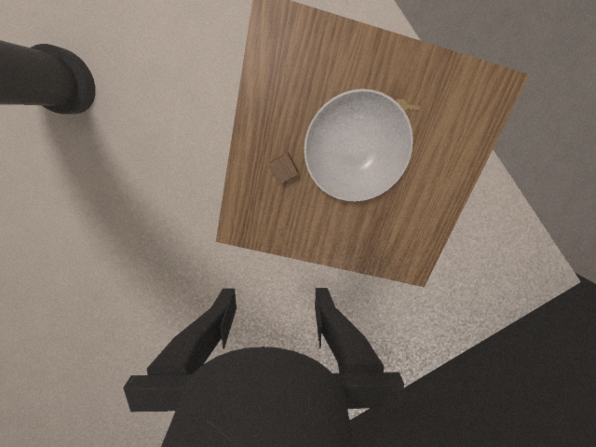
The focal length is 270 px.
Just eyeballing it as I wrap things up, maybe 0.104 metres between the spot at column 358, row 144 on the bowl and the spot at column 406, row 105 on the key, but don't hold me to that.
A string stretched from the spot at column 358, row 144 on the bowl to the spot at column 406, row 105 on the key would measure 0.09 metres.
